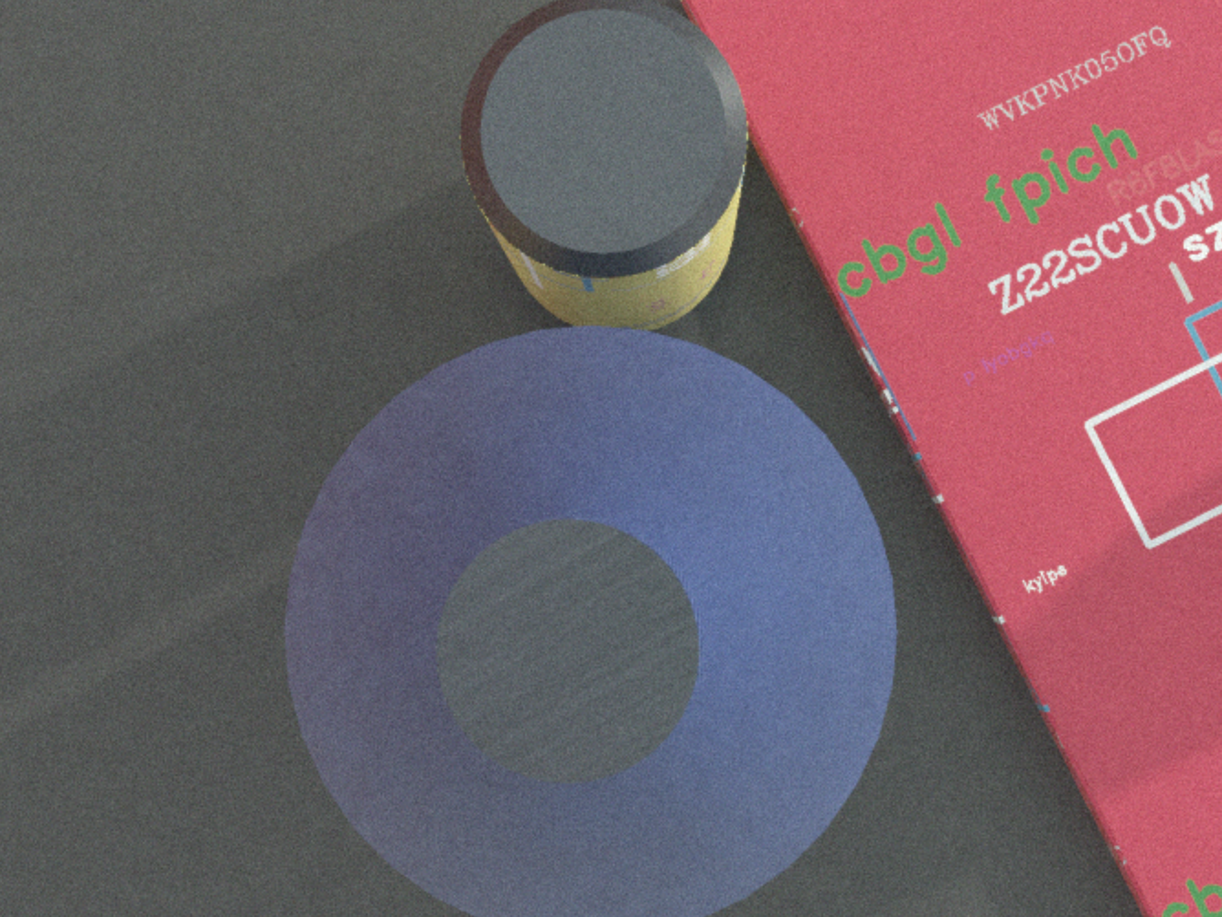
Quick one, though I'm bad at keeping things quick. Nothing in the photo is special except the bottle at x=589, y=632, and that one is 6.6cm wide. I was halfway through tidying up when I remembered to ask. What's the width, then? I'll go with the given 6.6cm.
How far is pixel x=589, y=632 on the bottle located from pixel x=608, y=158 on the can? It comes to 14.8cm.
